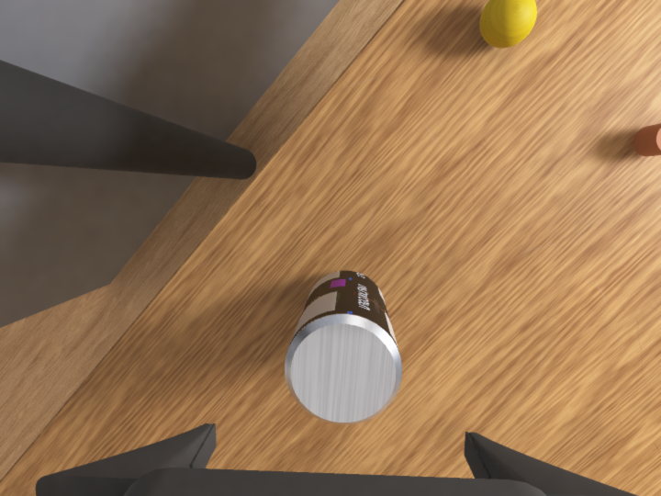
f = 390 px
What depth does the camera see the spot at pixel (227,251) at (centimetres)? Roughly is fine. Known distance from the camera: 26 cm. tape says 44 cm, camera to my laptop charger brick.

26 cm.

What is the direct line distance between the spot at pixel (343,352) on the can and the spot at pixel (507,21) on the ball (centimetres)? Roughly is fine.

Approximately 19 cm.

